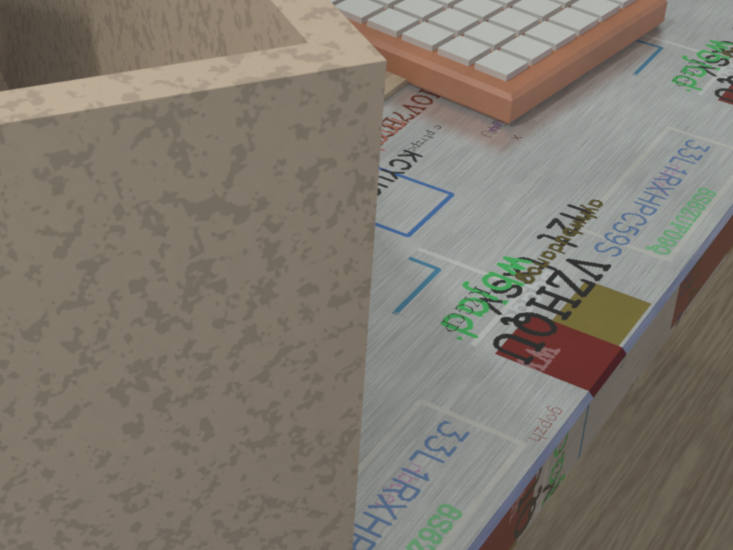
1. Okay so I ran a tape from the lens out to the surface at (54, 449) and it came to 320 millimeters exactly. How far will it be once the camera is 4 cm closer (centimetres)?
28 cm.
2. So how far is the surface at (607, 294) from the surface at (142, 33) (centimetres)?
20.1 cm.
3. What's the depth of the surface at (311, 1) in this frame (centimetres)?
32 cm.
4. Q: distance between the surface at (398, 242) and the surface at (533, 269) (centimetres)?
5 cm.
